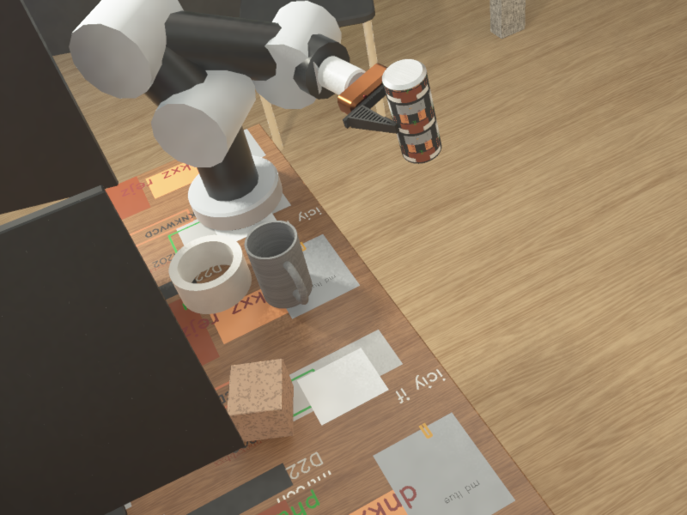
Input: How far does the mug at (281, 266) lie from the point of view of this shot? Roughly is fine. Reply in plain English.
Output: Depth: 34 inches.
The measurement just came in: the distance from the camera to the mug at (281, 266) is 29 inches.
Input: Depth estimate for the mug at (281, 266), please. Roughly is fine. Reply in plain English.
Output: 29 inches, going by the figure you gave.
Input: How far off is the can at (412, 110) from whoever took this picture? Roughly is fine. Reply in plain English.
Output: That's 28 inches.
